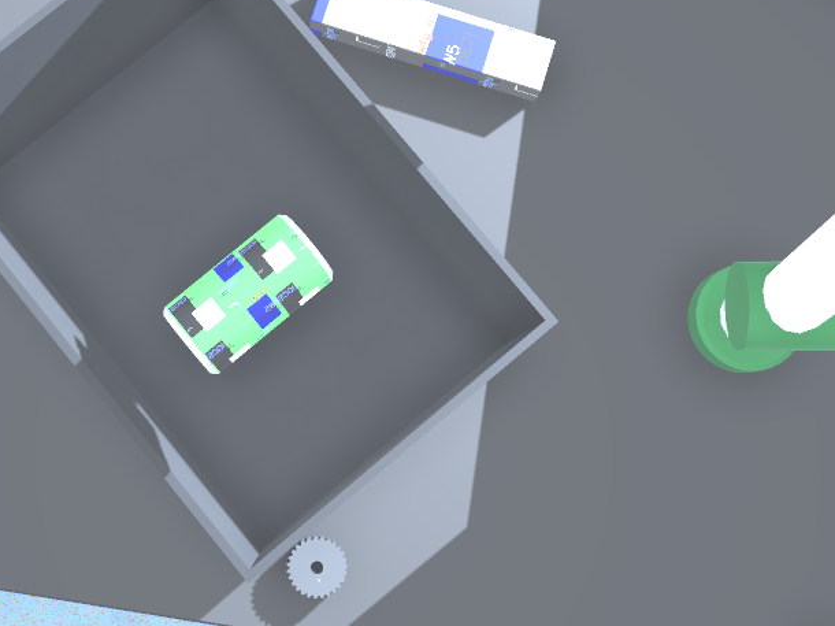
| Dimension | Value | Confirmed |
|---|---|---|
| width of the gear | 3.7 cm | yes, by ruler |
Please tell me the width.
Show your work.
Real size = 3.7 cm (as stated)
There's nothing to calculate: the width is 3.7 cm.
